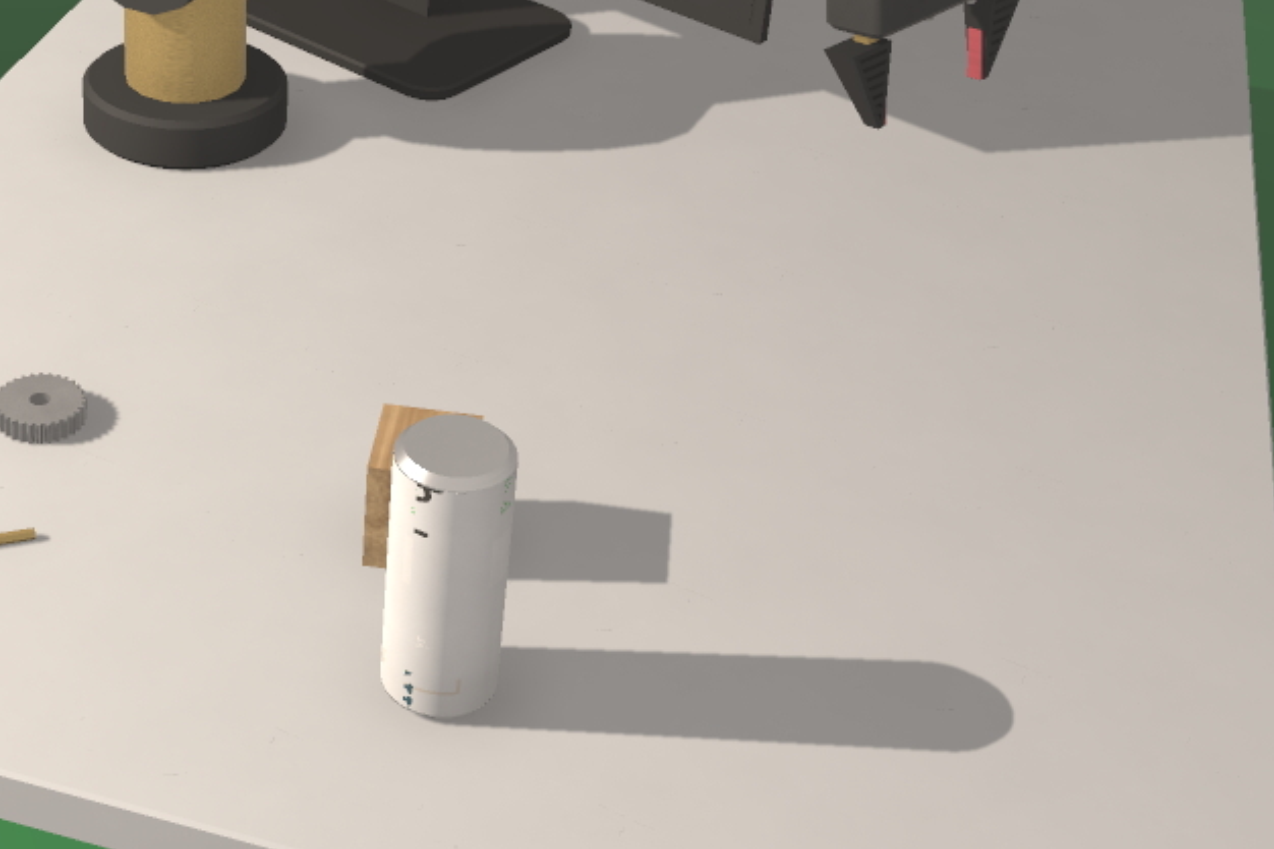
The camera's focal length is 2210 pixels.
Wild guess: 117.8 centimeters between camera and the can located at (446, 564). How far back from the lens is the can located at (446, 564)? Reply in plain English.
The depth at the can located at (446, 564) is 93.7 centimeters.

